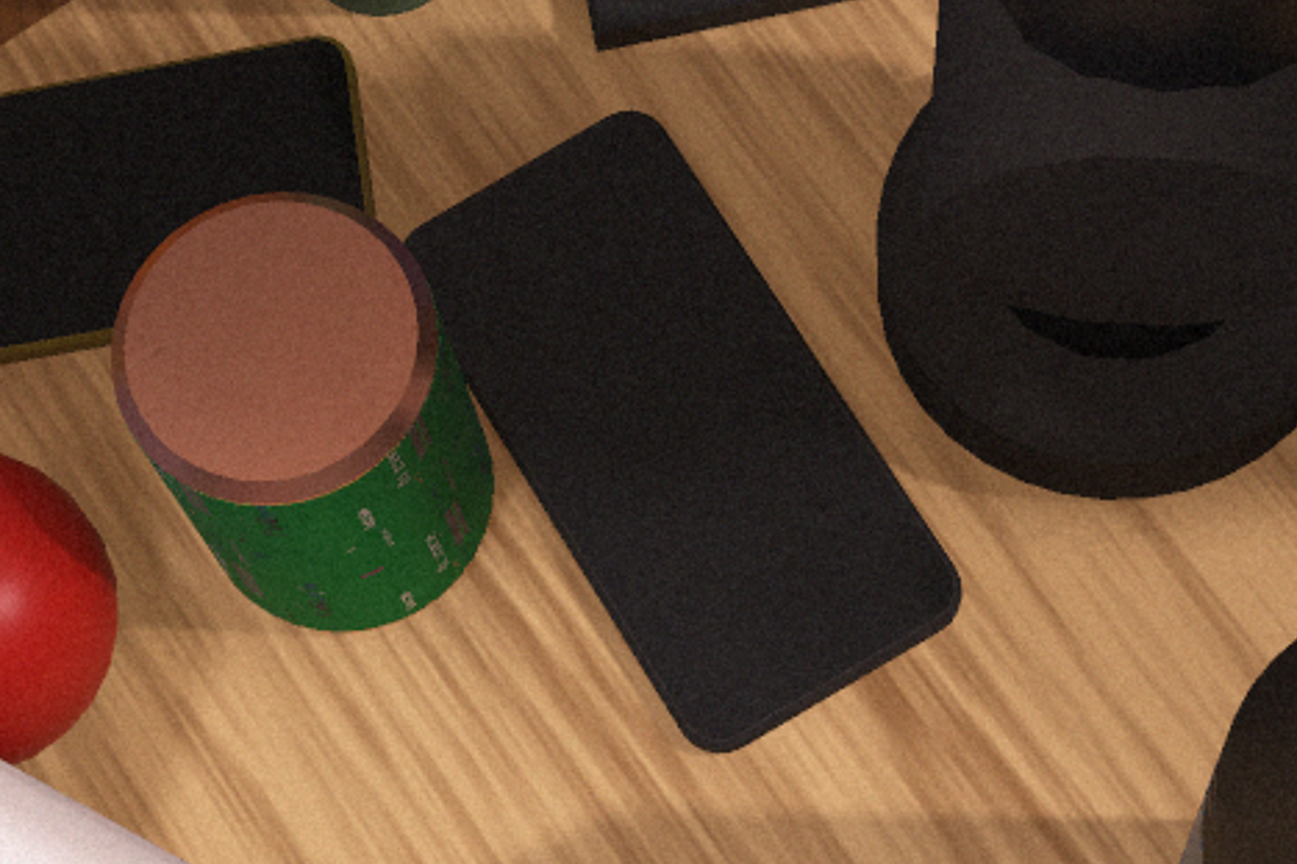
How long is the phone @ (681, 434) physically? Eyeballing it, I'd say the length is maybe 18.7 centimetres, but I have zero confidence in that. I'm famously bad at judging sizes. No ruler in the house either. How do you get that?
Depth ≈ 80.9 cm
Edges: (520, 167), (841, 687)
Apparent size = √((841 − 520)² + (687 − 167)²) = 611 px
Focal length ≈ 3270 px
Physical size = depth × apparent size / focal length = 80.9 × 611 / 3270 = 15.1 cm
